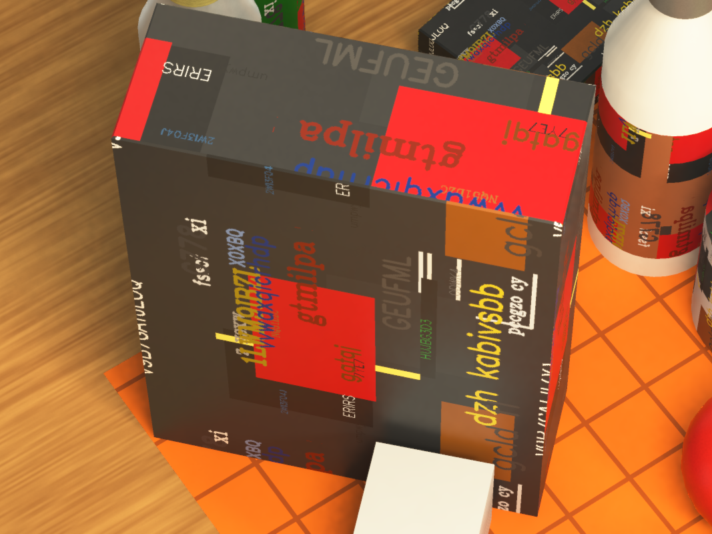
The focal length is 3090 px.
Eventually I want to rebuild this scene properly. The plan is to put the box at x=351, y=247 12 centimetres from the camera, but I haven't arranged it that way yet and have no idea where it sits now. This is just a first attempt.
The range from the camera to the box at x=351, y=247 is 112.7 centimetres.
